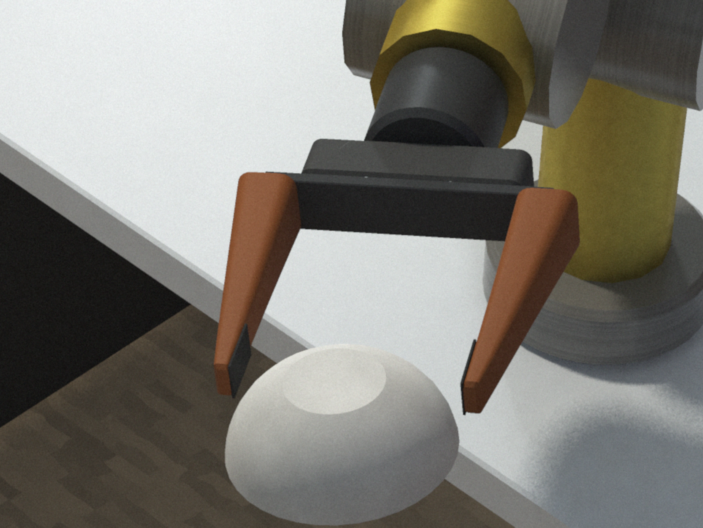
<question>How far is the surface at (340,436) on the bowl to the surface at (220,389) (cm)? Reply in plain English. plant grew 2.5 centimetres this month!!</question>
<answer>They're about 6.9 centimetres apart.</answer>
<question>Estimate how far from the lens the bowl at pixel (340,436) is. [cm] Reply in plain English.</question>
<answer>Roughly 116.1 centimetres from the viewpoint.</answer>
